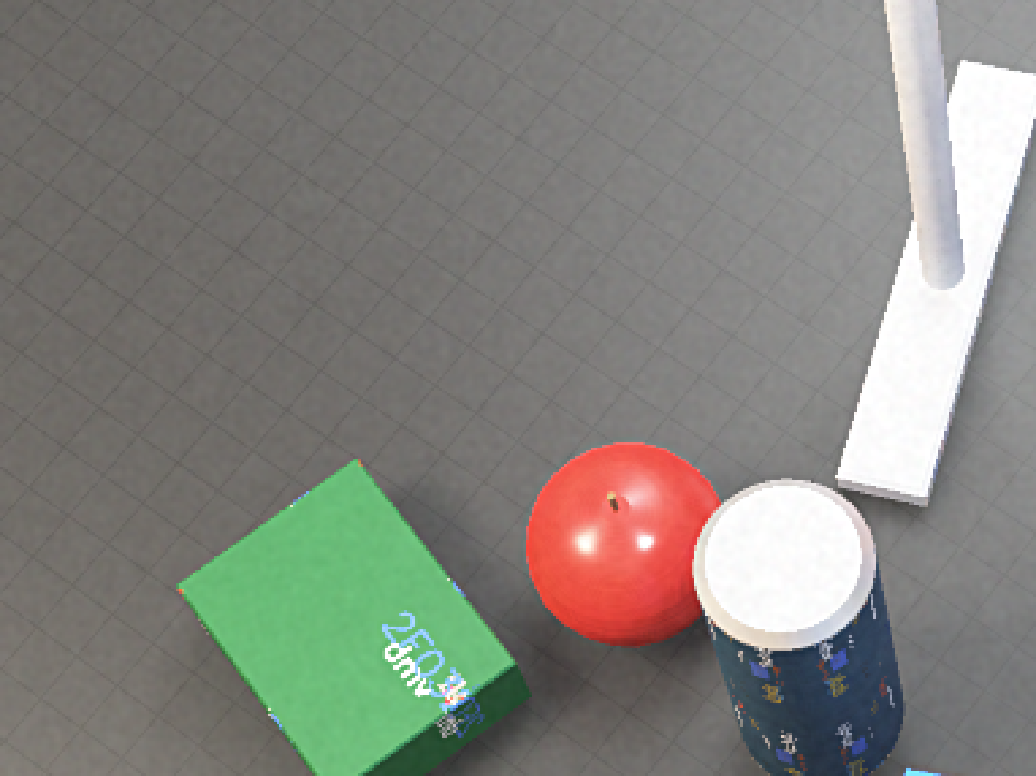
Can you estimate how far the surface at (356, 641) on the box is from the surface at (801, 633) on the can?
18.6 cm.
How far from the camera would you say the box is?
116.5 cm.
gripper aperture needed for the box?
7.1 cm.
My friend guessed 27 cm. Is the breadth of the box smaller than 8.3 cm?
Yes.
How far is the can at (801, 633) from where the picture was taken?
104.6 cm.
